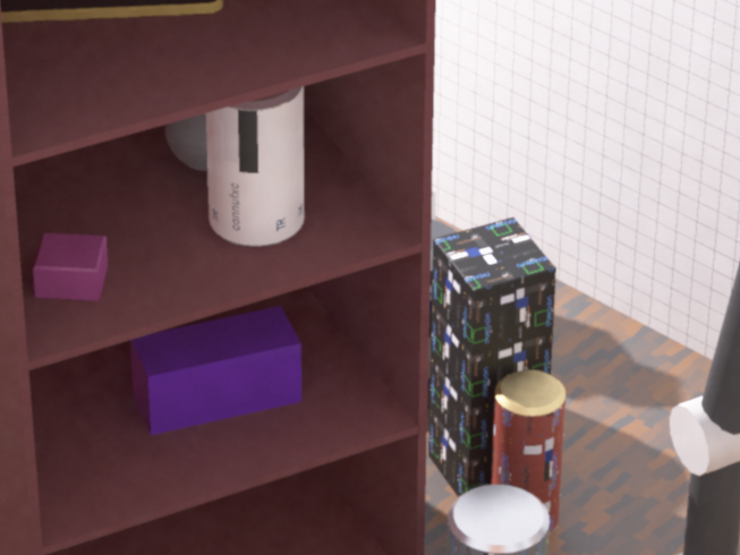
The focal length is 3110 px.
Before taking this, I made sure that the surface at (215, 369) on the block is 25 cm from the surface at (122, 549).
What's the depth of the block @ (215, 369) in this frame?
around 242 cm

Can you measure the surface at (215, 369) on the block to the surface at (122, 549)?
25 cm

